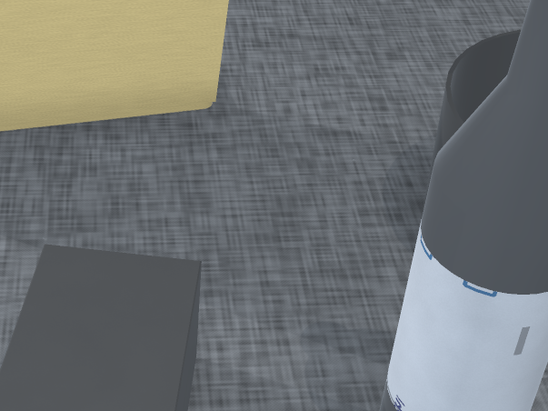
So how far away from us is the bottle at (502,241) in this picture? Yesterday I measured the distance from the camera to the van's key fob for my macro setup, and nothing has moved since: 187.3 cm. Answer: 46 cm
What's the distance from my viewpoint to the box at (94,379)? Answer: 50.9 cm
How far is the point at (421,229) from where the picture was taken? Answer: 50.6 cm
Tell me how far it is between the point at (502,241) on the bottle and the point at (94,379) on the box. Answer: 20.4 cm
